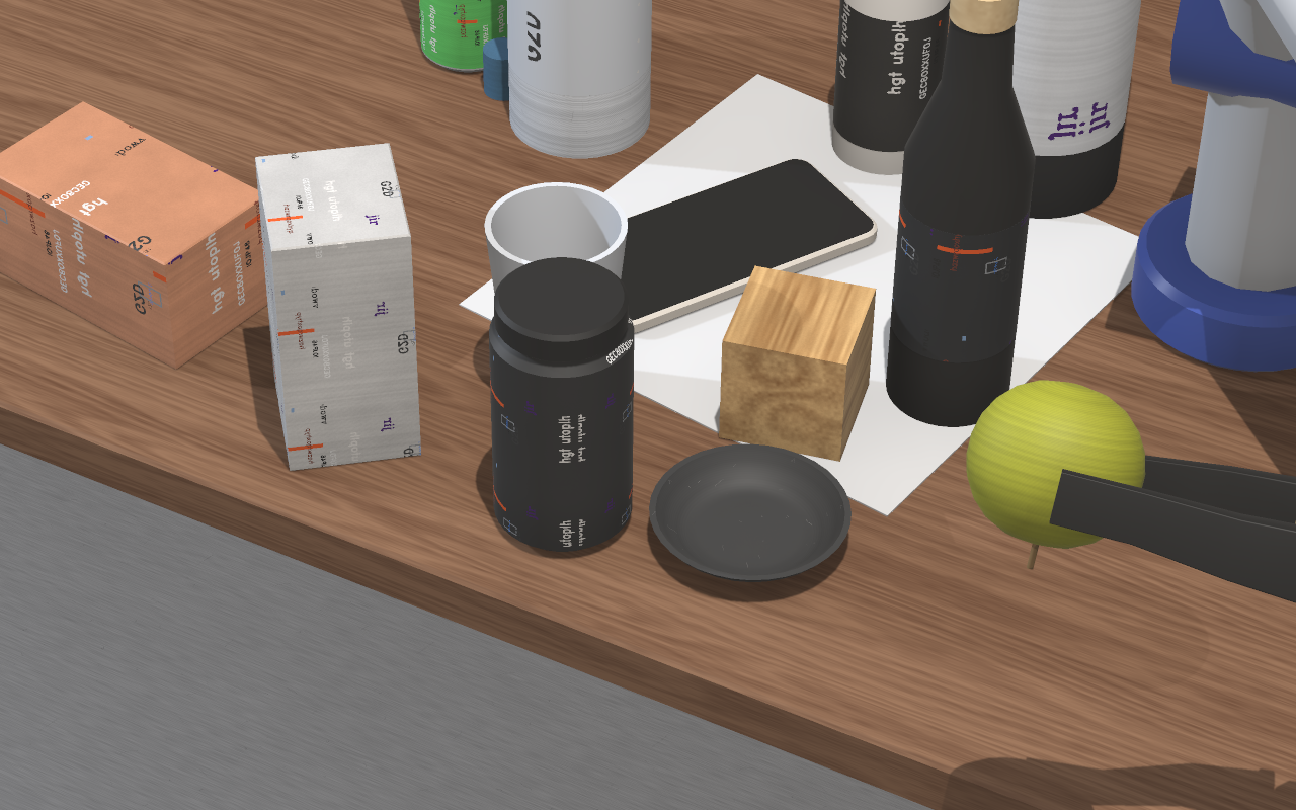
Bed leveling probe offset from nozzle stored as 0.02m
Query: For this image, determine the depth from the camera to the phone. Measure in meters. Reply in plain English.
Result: It's roughly 1.59m from the lens.
